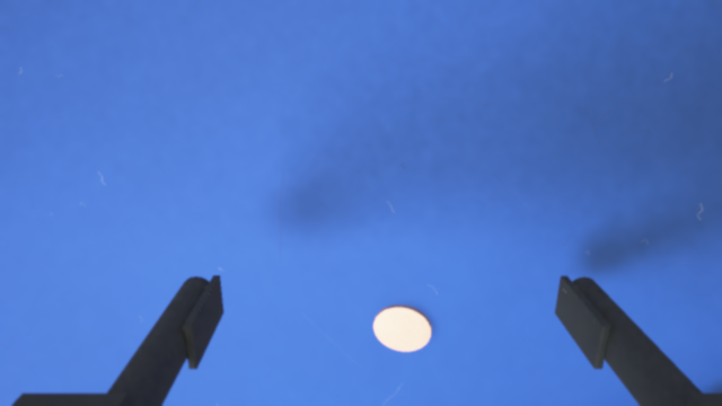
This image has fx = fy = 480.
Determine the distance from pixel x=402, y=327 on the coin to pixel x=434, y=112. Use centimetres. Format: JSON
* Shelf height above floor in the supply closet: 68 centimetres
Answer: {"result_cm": 8}
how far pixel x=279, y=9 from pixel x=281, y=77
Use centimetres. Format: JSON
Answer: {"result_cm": 1.8}
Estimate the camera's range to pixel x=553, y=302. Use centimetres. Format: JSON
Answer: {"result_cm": 15.9}
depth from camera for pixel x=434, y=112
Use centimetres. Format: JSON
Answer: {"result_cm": 13.6}
